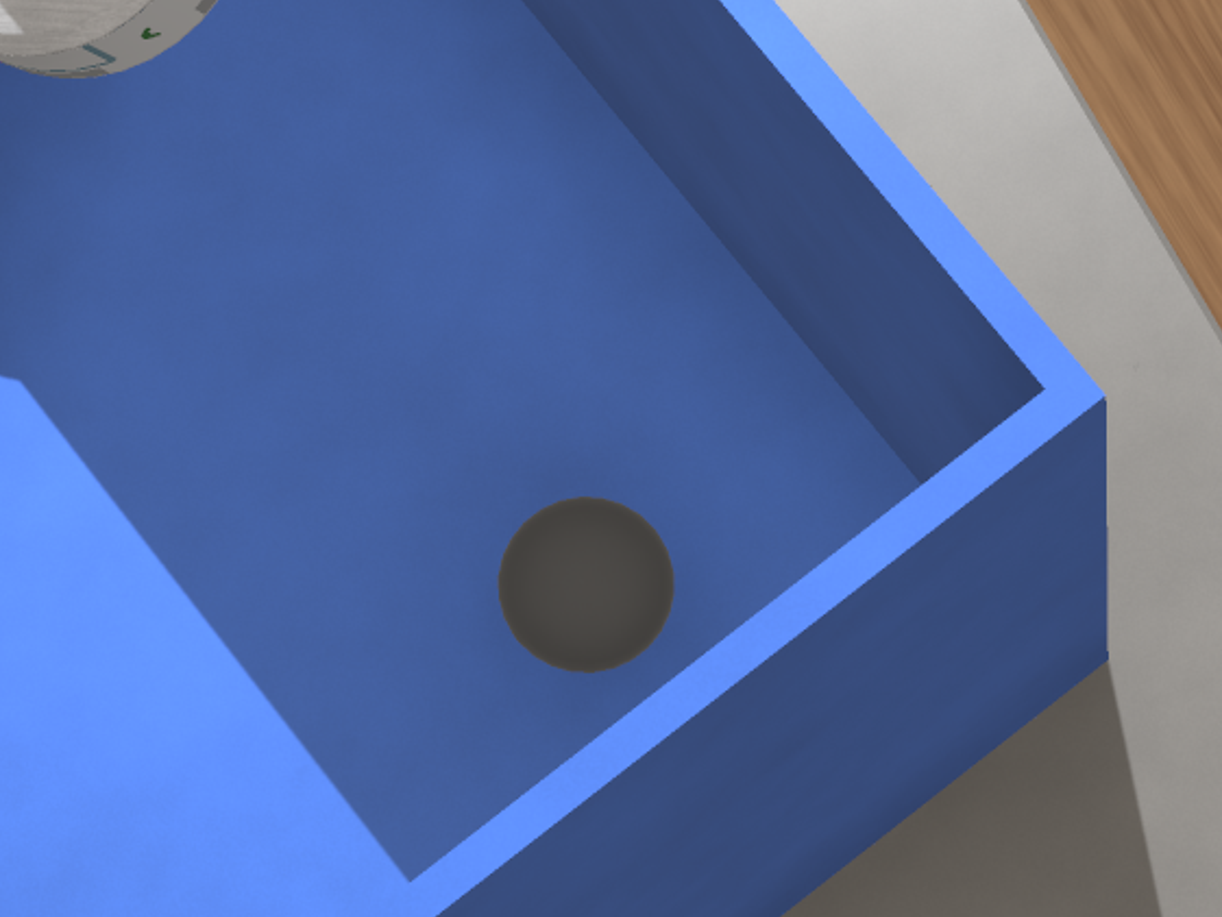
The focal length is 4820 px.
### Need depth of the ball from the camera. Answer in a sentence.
The depth is 1069 mm.

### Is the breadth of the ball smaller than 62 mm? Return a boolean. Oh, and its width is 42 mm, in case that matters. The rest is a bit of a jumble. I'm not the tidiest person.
True.

